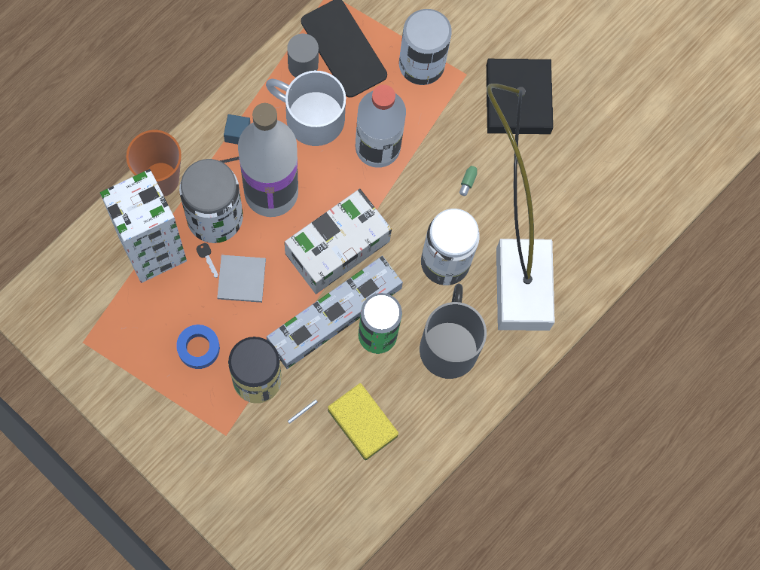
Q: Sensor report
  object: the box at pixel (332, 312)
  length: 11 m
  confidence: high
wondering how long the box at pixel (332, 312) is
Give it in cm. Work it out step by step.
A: 11 m can't be right, so I'll go by the picture.
Depth: about 212.4 cm
Opposite edges: (278, 351), (393, 271)
Size in the image = sqrt((393 - 278)^2 + (351 - 271)^2) = 140 px
Focal length: about 1580 px
Physical size = depth * size in the image / focal length = 212.4 * 140 / 1580 = 18.8 cm
